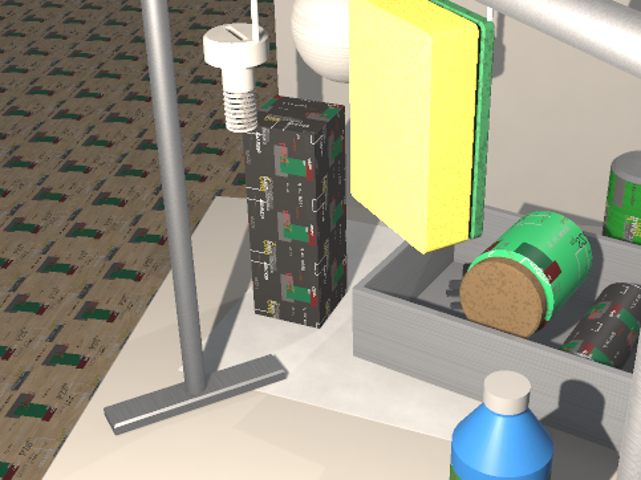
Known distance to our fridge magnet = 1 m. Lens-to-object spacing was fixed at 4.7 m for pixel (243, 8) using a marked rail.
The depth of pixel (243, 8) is 4.7 m.
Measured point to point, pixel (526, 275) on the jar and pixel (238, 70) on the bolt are 0.378 m apart.
